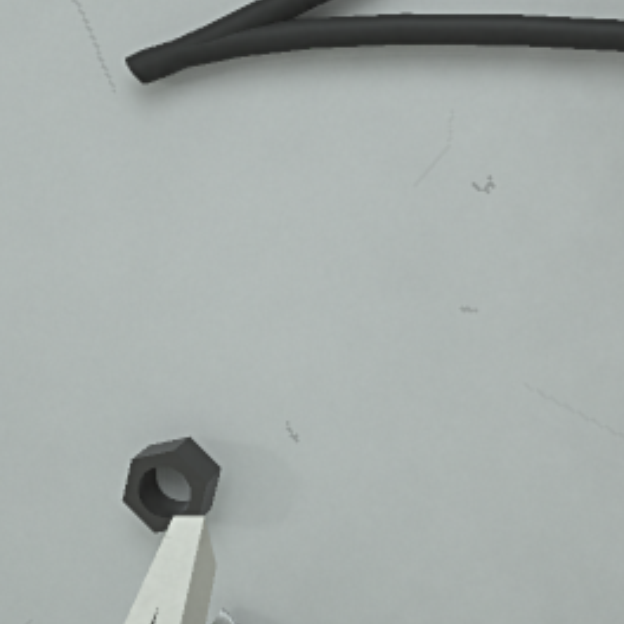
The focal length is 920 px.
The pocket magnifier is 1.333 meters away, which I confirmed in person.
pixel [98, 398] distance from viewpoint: 0.199 meters.
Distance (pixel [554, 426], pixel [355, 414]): 0.04 meters.
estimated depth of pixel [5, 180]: 0.194 meters.
